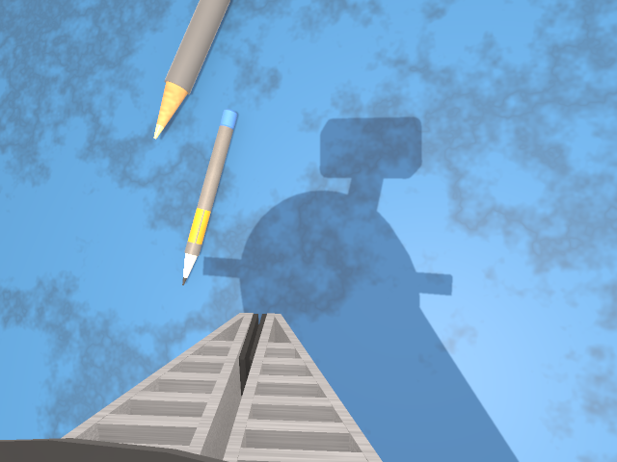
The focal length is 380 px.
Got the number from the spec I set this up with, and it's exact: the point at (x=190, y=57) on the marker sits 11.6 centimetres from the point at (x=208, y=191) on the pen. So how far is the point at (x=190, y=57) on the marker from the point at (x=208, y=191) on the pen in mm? 116
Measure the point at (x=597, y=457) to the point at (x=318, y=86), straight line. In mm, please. 324
